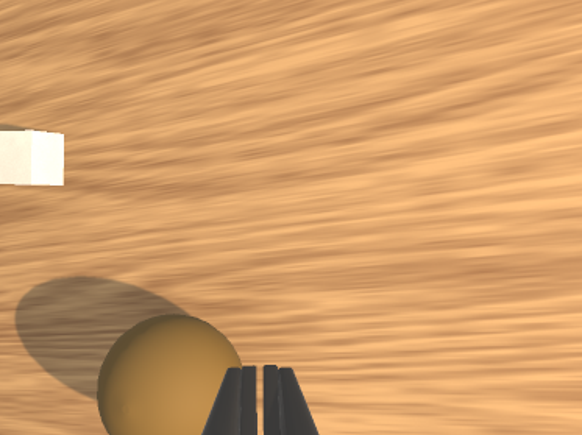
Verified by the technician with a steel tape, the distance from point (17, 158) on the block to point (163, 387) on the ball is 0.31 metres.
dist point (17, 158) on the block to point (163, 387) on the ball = 0.31 metres
